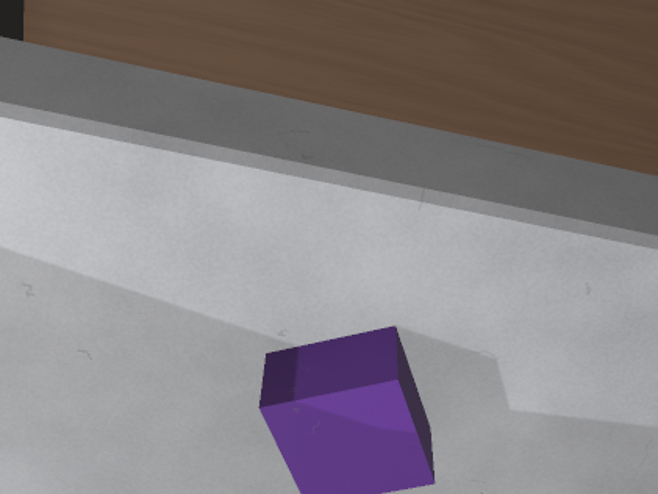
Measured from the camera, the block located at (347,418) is 189mm away.
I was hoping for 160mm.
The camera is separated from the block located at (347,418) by 189mm.
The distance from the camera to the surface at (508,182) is 187mm.
